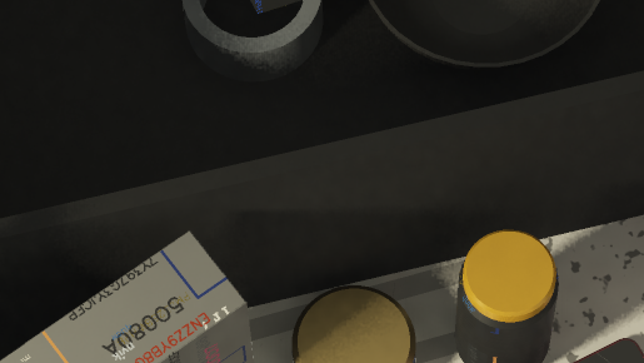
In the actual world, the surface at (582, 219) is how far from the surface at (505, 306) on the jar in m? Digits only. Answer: 0.17
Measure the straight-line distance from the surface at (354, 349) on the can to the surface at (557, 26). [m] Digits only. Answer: 0.29
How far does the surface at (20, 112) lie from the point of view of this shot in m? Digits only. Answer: 2.08
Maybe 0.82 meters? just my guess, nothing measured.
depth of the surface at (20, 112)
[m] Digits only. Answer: 2.08
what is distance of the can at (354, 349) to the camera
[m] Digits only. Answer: 1.97
